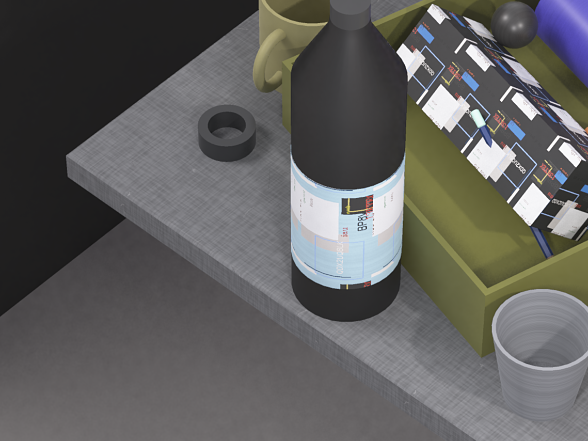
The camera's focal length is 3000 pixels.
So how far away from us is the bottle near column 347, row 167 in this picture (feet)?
7.4
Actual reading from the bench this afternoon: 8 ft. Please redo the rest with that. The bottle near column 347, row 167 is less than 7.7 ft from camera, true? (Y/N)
N
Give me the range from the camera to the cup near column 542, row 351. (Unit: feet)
8.3
